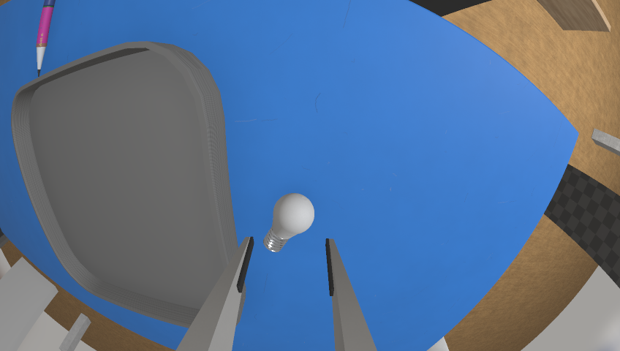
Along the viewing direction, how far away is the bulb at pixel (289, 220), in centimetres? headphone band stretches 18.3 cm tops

Approx. 16.2 cm

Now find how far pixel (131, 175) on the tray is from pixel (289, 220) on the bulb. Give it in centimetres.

Approx. 15.4 cm

